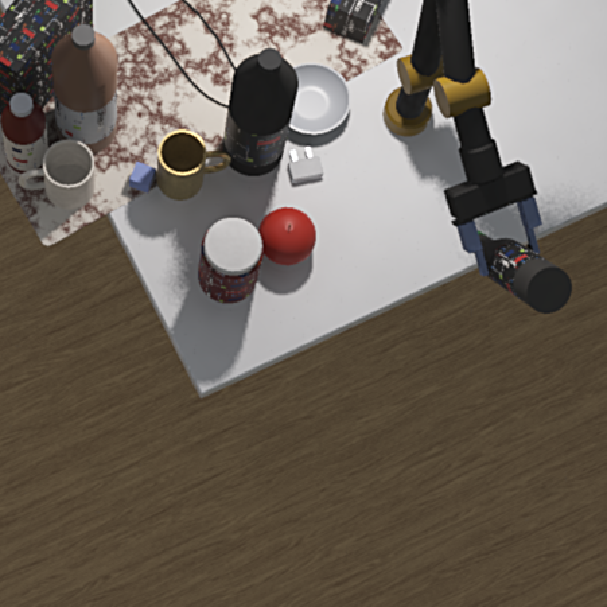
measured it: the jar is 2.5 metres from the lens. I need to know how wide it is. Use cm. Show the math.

Distance ≈ 250.0 cm, as given
Opposite edges: (201, 254), (260, 266)
Span in the image = √((260 − 201)² + (266 − 254)²) = 60 px
Focal length ≈ 1890 px
Real span = distance × span in the image ÷ focal length = 250.0 × 60 ÷ 1890 = 7.9 cm
